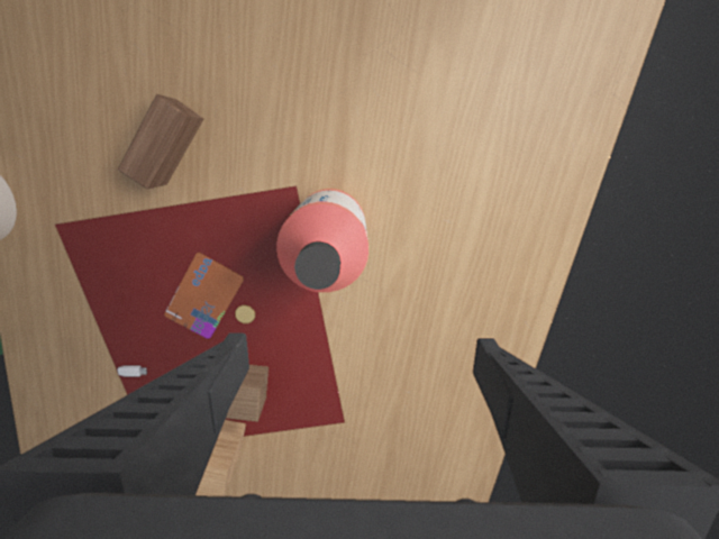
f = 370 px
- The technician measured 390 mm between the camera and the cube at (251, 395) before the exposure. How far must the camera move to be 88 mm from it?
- 302 mm
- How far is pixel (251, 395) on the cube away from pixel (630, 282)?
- 1436 mm
